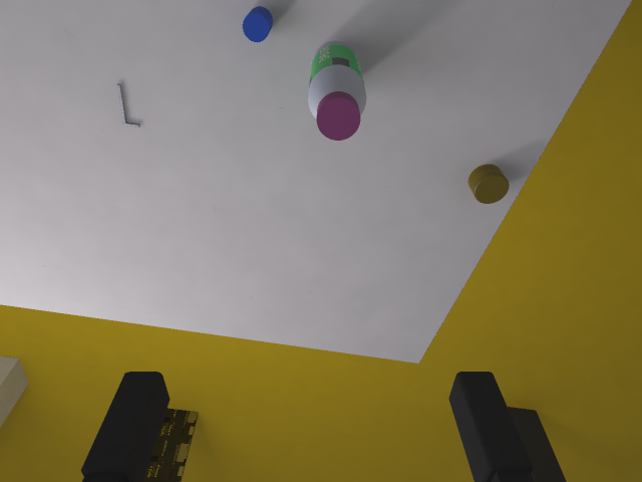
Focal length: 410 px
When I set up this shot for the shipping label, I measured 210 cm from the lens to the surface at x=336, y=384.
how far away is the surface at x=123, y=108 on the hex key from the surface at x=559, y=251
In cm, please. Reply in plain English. A straight line from the surface at x=123, y=108 on the hex key to the surface at x=559, y=251 would be 159.4 centimetres long.
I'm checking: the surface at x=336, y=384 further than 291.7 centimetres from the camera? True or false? false
